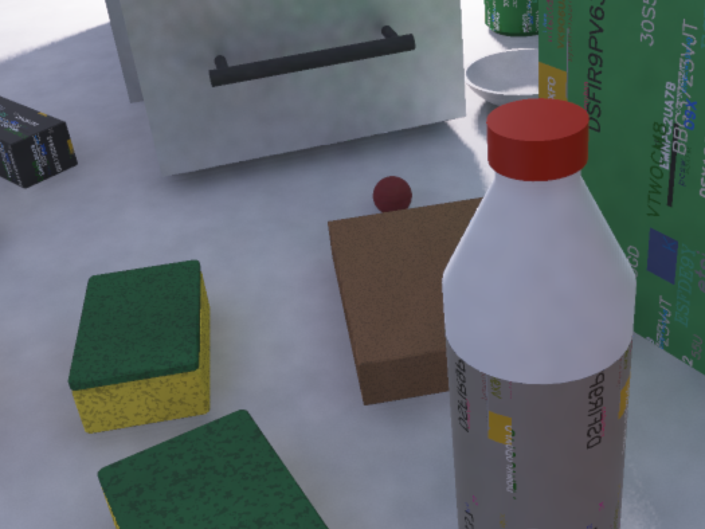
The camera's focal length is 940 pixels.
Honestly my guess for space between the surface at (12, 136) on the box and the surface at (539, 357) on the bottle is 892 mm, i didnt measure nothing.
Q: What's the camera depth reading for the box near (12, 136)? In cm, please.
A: ~69.6 cm.
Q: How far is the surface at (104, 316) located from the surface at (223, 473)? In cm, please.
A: ~14.1 cm.
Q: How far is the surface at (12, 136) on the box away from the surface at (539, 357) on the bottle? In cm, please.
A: ~52.5 cm.
